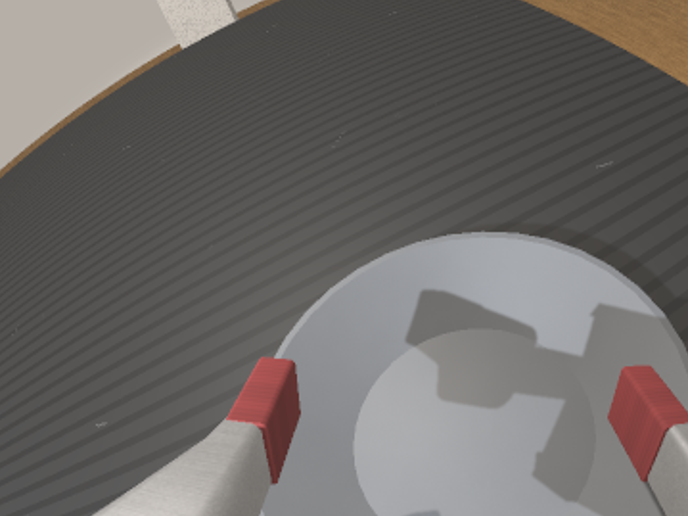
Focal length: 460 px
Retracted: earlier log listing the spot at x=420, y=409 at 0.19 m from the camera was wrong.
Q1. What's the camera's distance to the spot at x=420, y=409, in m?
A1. Estimated at 0.162 m.

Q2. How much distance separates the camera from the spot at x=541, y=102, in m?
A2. Looks like 0.252 m.

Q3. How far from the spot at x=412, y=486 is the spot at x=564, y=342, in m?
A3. Approximately 0.077 m.

